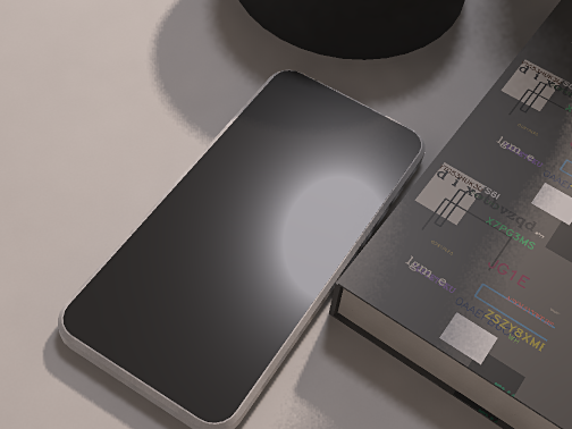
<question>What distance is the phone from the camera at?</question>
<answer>33.8 centimeters.</answer>
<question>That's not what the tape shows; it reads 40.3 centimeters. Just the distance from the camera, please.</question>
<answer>40.3 centimeters.</answer>
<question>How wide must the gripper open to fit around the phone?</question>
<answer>8.7 centimeters.</answer>
